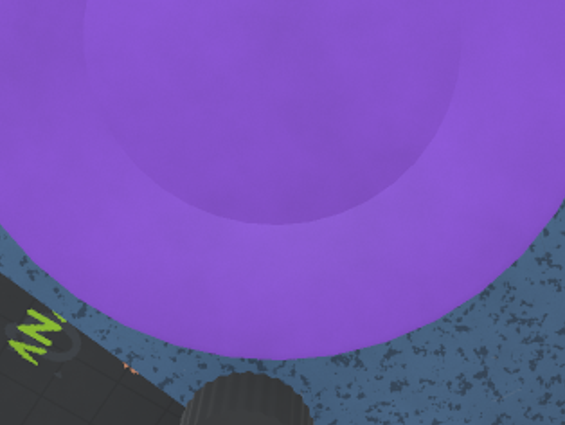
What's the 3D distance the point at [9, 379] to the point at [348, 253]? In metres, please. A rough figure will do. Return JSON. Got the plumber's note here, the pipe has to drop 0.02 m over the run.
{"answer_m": 0.16}
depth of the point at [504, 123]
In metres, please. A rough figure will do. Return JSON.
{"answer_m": 0.39}
